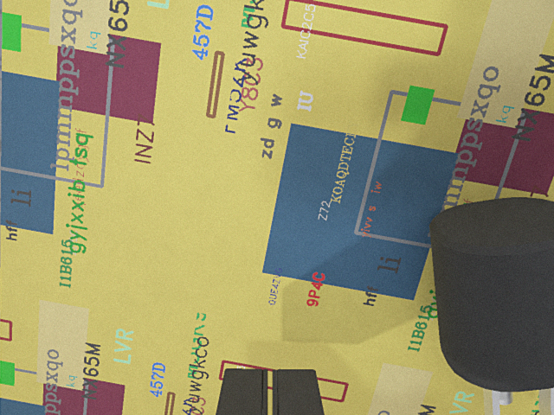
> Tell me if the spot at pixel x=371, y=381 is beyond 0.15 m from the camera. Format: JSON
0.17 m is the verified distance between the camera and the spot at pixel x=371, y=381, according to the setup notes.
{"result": true}
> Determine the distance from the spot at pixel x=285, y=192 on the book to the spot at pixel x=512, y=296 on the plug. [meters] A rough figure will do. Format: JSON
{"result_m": 0.06}
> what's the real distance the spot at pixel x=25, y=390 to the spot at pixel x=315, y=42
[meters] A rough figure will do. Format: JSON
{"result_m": 0.15}
